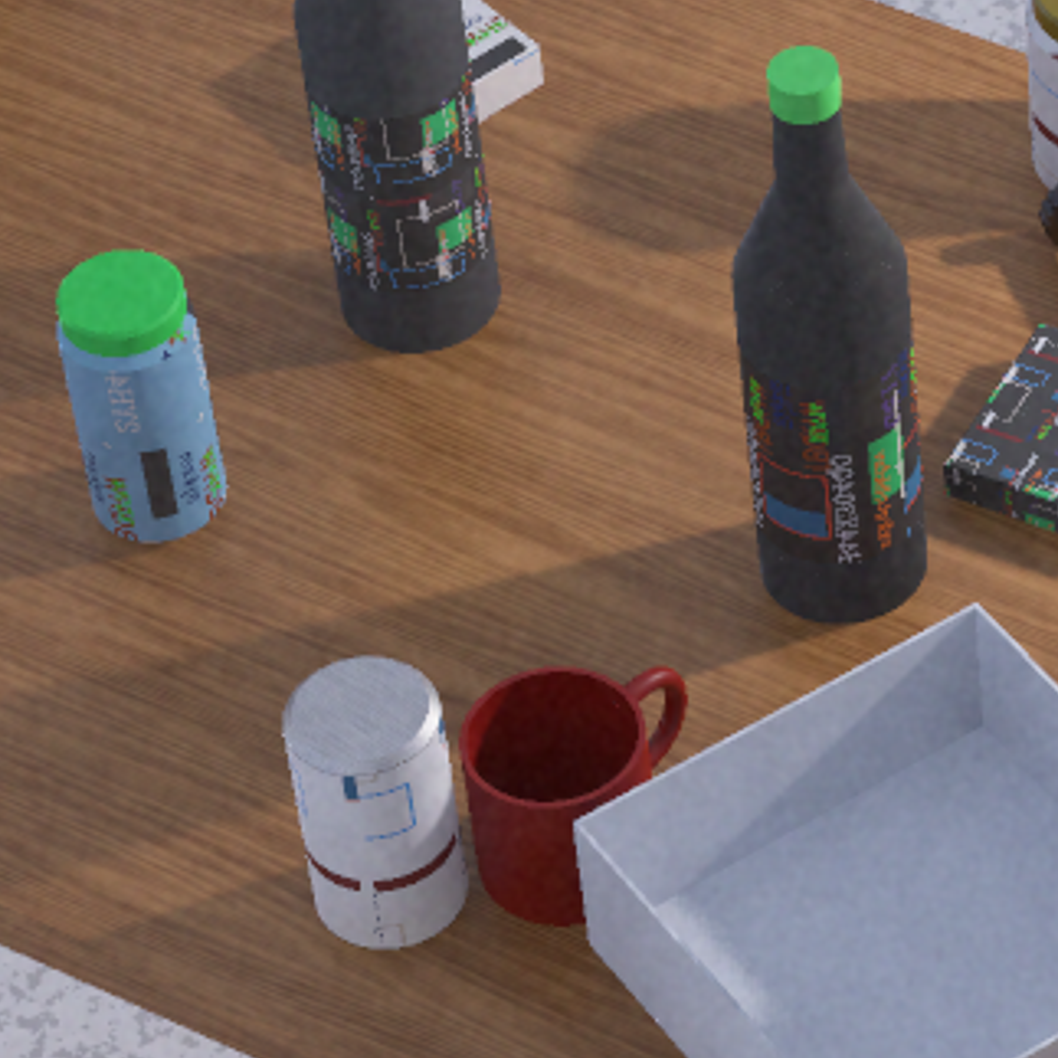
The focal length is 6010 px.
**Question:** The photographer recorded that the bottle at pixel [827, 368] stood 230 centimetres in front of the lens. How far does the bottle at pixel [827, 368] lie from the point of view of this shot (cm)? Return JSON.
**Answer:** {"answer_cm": 230}

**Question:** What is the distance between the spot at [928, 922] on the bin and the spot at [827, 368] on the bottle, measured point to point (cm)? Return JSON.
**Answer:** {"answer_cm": 21}

